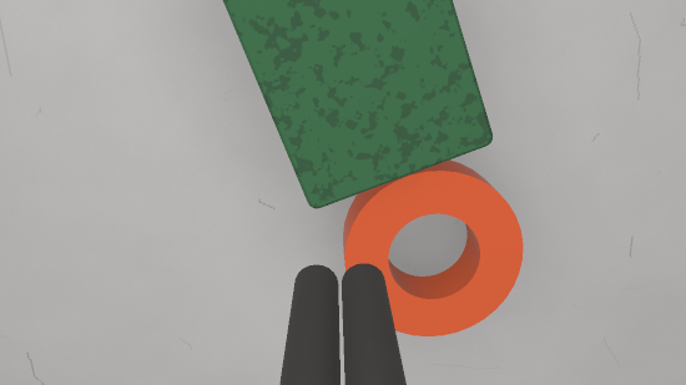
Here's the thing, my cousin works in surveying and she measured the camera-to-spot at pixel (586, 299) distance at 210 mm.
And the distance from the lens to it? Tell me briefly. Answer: The depth is 210 mm.
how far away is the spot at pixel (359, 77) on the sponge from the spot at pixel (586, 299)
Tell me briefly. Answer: 120 mm
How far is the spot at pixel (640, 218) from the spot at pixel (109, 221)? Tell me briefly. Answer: 181 mm
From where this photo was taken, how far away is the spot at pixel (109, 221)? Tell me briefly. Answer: Depth: 195 mm.
